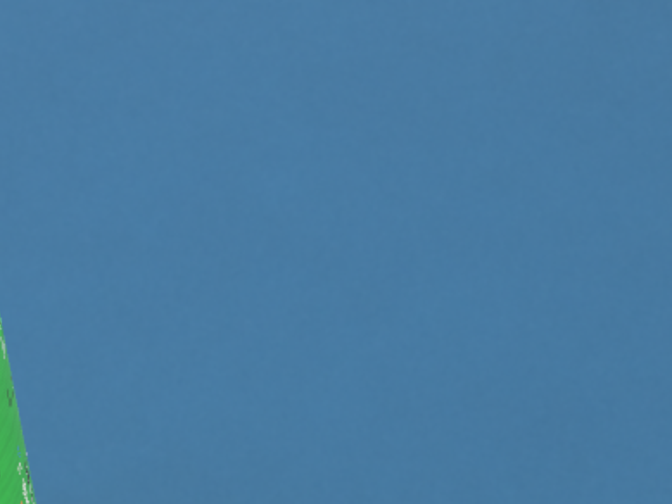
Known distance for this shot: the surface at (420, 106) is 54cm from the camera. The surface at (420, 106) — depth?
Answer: 54cm.
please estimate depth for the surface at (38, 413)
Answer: The camera is 42.5cm from the surface at (38, 413).
